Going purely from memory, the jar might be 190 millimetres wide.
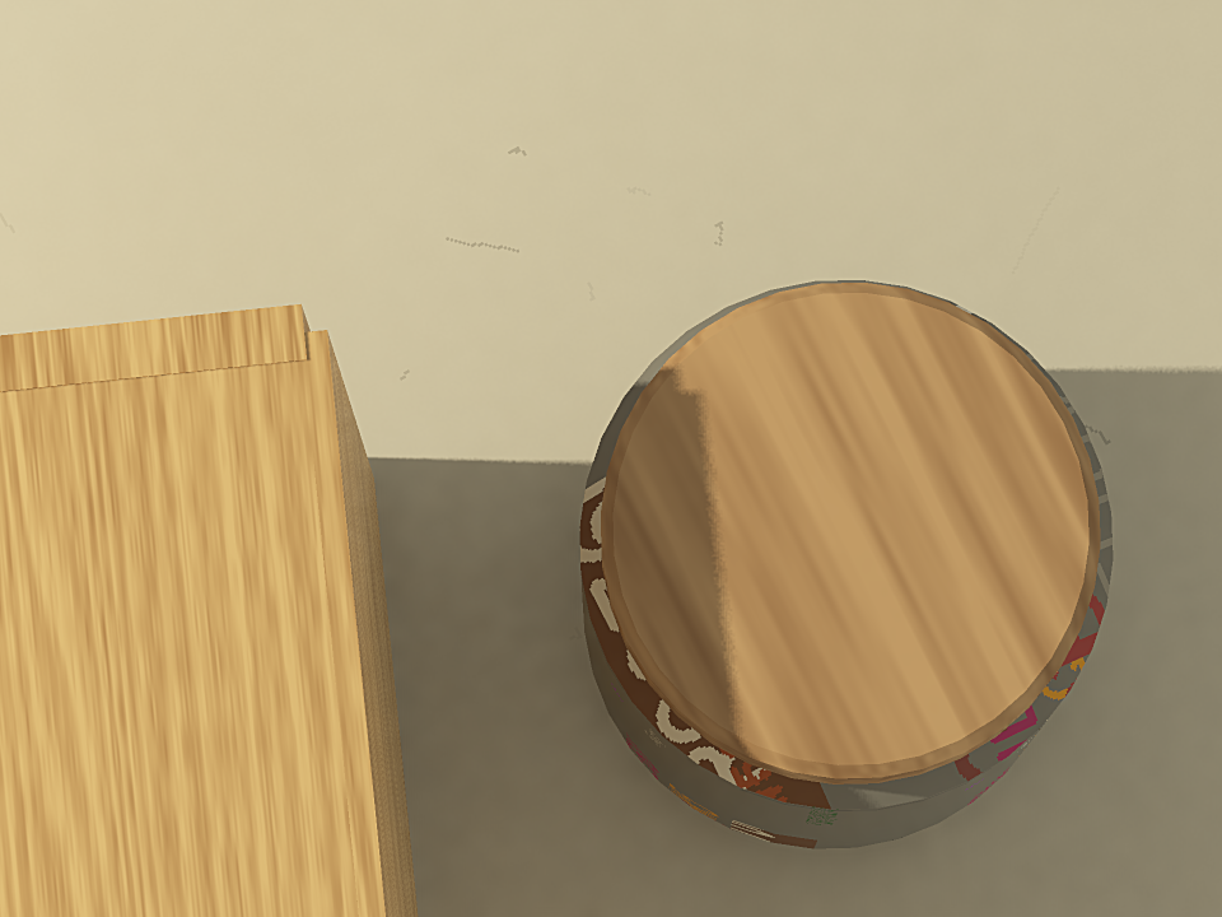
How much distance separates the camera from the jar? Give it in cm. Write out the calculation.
Real size ≈ 8.6 cm
Edge pixels: (581, 564), (1111, 564)
Size in the image = 1111 - 581 = 530 px
Focal length ≈ 5840 px
Depth = focal length × real size / size in the image = 5840 × 8.6 / 530 = 94.8 cm
